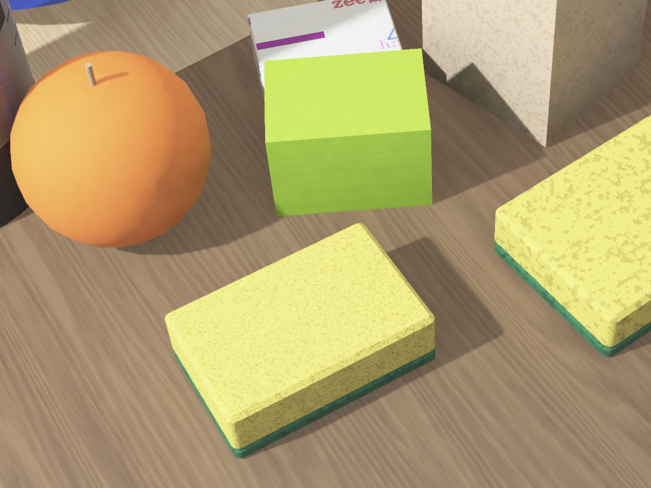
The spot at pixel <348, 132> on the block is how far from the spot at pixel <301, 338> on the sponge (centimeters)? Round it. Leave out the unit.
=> 9
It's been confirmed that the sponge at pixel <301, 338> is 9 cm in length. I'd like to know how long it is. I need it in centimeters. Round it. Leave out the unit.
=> 9
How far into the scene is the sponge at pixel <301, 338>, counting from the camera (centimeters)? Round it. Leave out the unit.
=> 52
